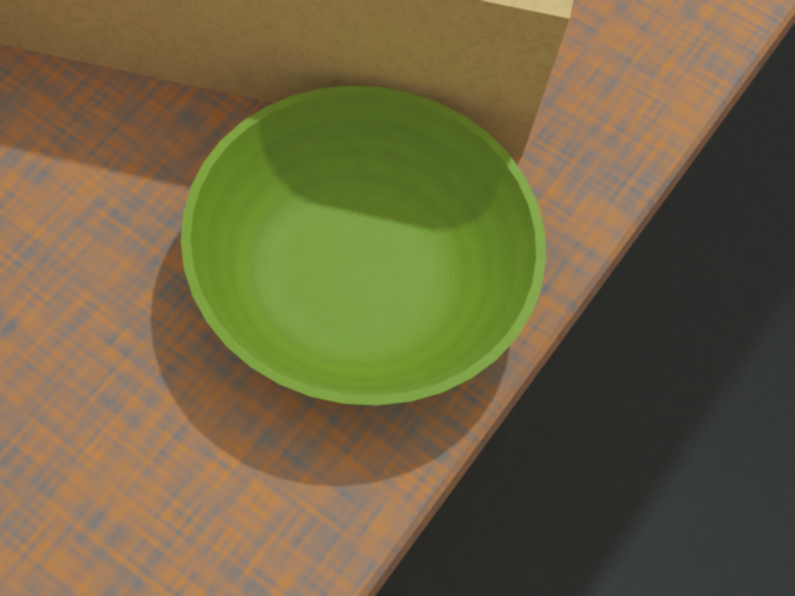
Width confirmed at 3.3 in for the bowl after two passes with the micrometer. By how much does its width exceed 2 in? 1.3 in
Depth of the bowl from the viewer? approximately 12.8 in
